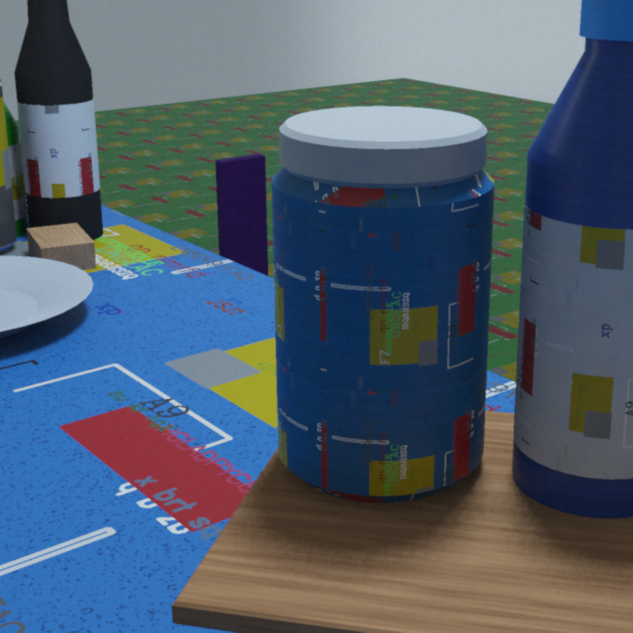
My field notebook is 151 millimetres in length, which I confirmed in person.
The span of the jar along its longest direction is 138 millimetres.
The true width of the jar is 73 millimetres.
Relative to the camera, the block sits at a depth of 839 millimetres.
